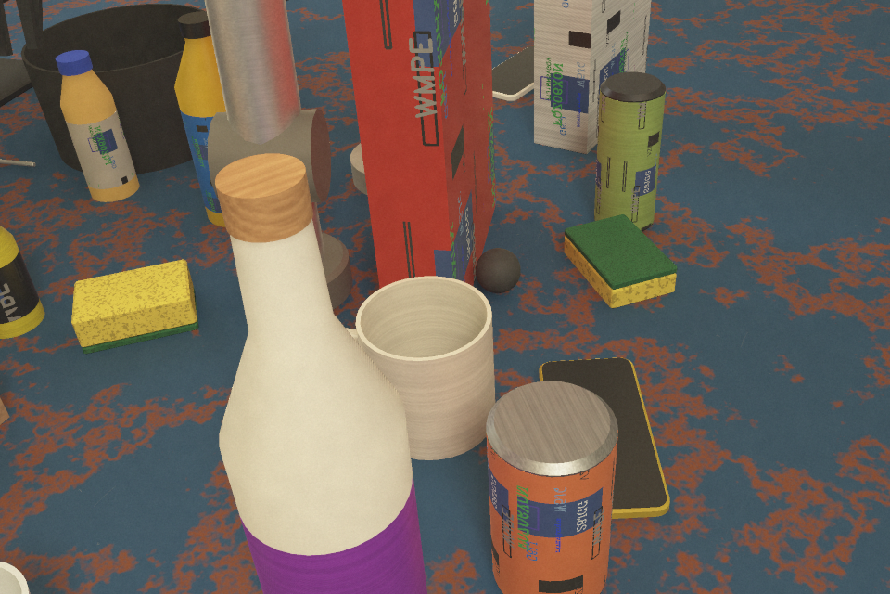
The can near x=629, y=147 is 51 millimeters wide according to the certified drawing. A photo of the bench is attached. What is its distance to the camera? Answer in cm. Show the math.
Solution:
Physical size ≈ 5.1 cm, as given
Edges: (597, 148), (659, 153)
Size in the image = √((659 - 597)² + (153 - 148)²) = 62 px
Focal length ≈ 890 px
Depth = focal length · physical size / size in the image = 890 · 5.1 / 62 = 73.2 cm
